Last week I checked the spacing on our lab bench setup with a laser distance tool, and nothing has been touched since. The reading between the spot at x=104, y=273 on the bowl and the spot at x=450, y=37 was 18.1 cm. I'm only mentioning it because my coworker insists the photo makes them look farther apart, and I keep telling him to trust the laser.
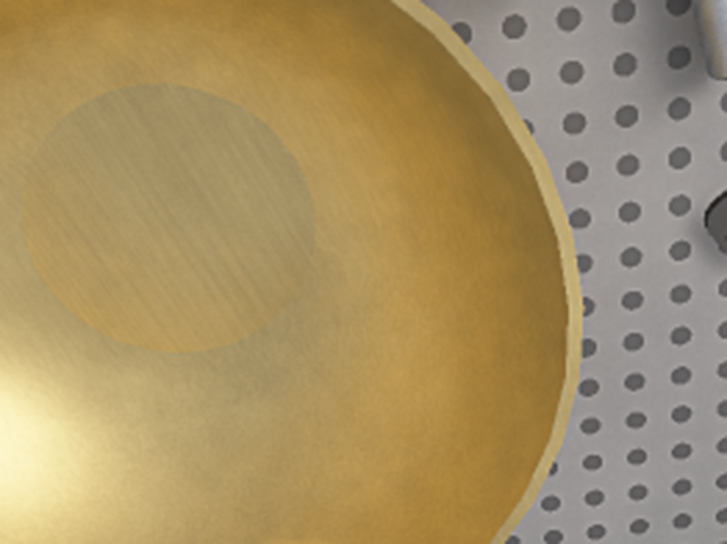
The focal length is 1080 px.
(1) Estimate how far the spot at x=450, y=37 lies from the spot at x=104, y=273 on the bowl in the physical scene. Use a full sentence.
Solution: Taking depth into account, the spot at x=104, y=273 on the bowl and the spot at x=450, y=37 are 18.1 cm apart.
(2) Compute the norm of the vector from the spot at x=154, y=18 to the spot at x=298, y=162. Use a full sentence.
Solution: In the real scene, the spot at x=154, y=18 and the spot at x=298, y=162 are separated by 6.7 cm, point to point.
